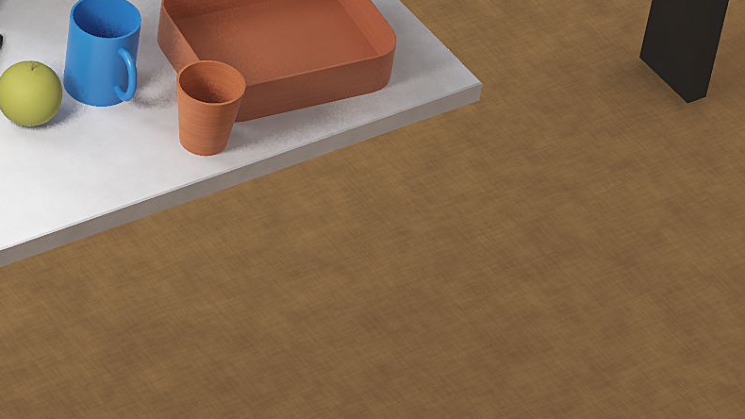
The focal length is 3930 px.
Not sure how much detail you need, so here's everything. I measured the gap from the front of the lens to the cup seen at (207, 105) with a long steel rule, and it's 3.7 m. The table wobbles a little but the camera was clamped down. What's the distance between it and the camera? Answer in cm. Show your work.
Distance = 370.0 cm, as given
So the depth is 370.0 cm.
